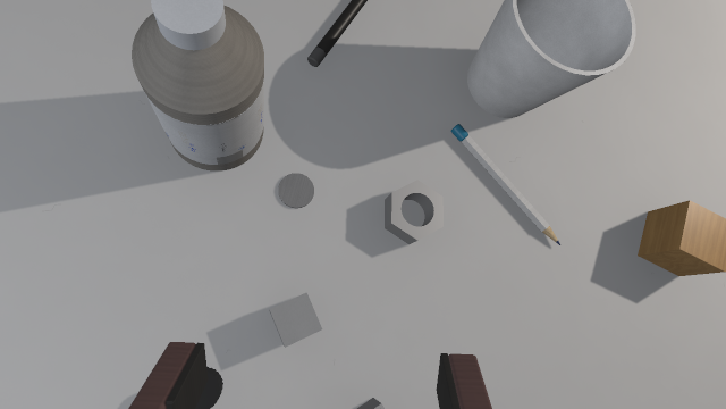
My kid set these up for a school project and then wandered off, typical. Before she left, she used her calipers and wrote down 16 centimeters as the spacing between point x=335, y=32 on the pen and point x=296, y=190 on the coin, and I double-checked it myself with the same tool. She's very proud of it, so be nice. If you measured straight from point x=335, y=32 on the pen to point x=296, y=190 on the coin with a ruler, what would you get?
I get 16 centimeters.

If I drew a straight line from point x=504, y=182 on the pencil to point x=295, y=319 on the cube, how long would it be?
Straight line: 23.8 centimeters.

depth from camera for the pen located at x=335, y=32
The depth is 45.4 centimeters.

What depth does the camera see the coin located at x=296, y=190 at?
It's 42.1 centimeters away.

